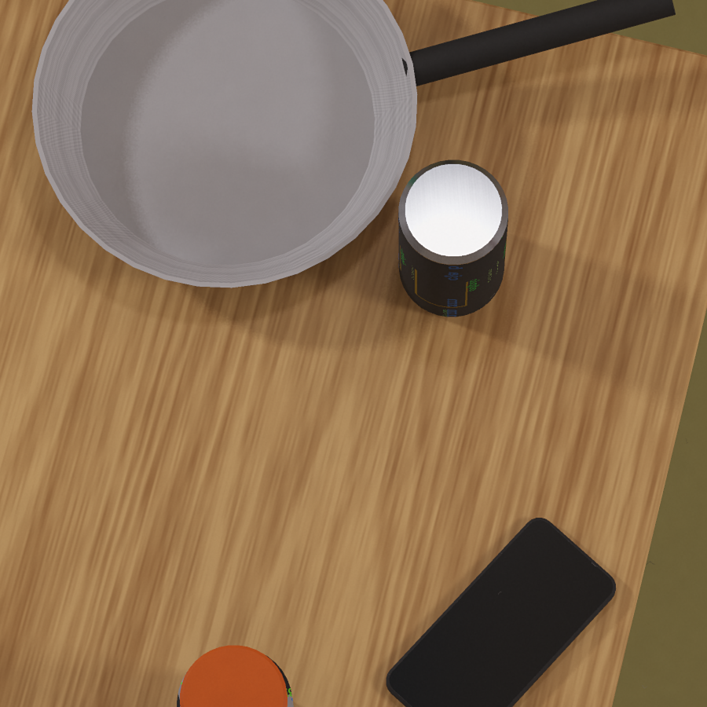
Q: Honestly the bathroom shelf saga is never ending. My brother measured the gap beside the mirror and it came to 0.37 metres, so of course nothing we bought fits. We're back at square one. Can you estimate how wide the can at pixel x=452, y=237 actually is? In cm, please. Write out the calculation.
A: Depth ~ 240.1 cm
Edge pixels: (398, 238), (506, 238)
Size in pixels = 506 - 398 = 108 px
Focal length ~ 4010 px
Physical size = depth * size in pixels / focal length = 240.1 * 108 / 4010 = 6.5 cm
